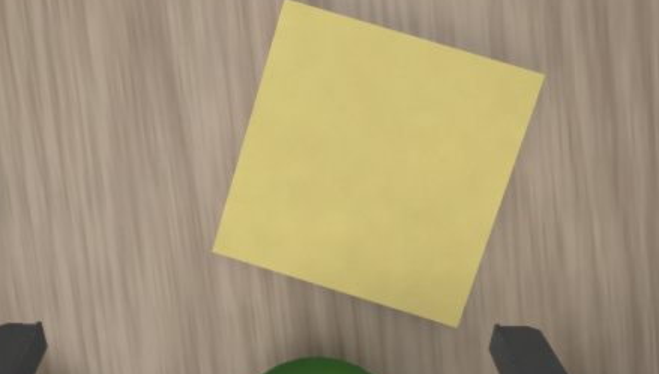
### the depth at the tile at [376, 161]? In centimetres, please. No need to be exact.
18

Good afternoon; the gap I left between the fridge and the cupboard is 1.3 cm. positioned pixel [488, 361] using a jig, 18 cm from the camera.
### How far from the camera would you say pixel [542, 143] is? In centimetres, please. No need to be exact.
18

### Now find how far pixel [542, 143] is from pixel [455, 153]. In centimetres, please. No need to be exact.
3

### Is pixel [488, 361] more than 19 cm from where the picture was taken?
No

